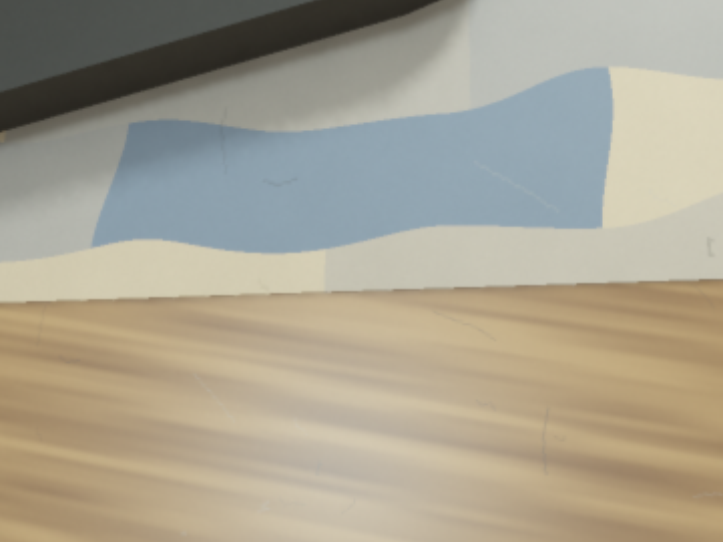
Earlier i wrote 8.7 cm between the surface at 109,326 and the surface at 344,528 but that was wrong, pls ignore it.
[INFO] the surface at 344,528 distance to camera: 20.9 cm
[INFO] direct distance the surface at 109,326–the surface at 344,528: 6.2 cm
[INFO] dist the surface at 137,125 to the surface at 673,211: 11 cm
